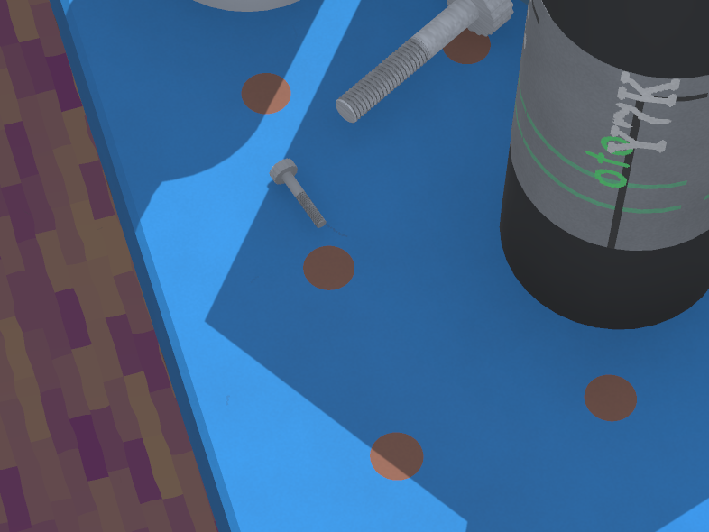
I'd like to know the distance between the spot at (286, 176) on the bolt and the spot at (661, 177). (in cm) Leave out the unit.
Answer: 12
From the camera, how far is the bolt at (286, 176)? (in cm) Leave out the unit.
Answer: 74.5
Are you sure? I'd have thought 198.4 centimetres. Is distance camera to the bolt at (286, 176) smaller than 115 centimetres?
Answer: yes
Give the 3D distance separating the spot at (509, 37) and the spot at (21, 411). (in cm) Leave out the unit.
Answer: 84
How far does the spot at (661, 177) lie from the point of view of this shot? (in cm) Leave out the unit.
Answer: 66.6
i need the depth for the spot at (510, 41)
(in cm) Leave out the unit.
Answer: 77.5
